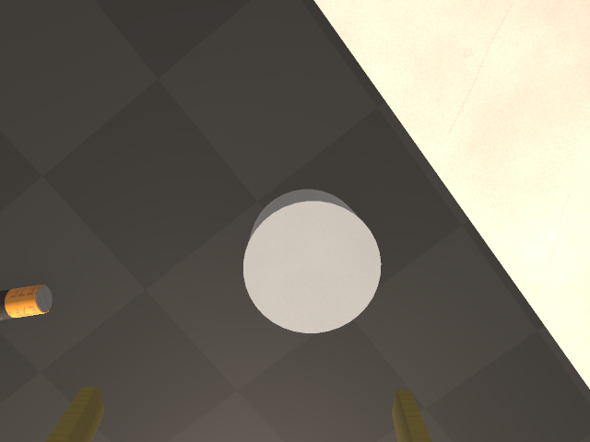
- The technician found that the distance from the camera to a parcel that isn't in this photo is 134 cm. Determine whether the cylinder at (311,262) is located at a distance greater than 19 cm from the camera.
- Nope.
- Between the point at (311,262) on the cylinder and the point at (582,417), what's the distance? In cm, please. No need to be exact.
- About 14 cm.
